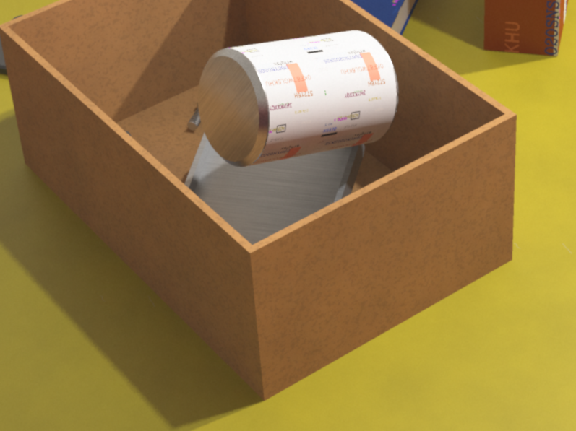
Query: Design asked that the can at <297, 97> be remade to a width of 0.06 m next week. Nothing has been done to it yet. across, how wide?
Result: Close to 0.07 m.
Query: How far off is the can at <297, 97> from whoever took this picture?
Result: 1.04 m, roughly.
